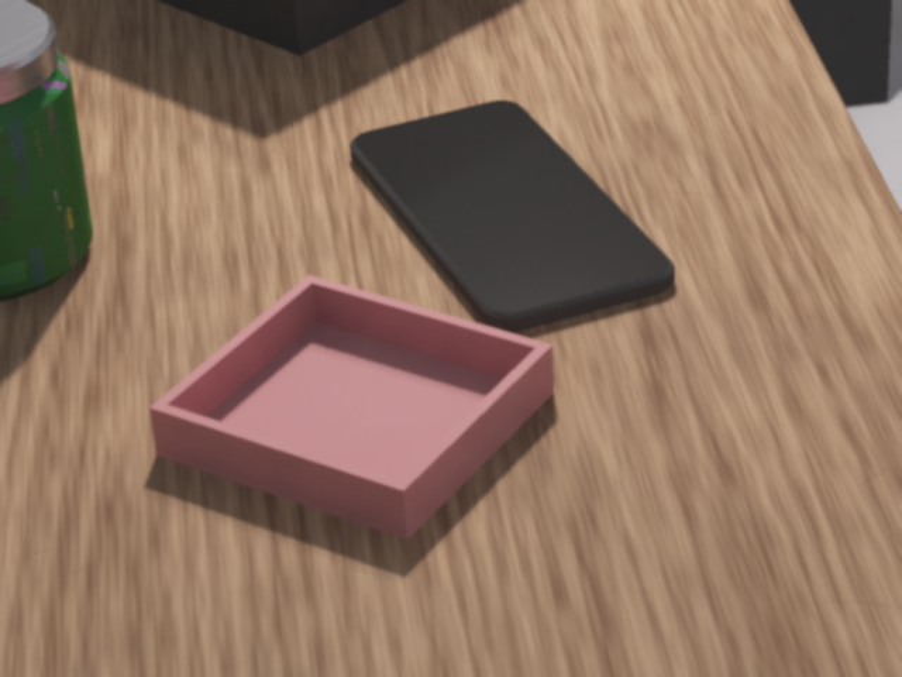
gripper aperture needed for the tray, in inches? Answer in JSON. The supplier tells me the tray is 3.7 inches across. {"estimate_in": 3.7}
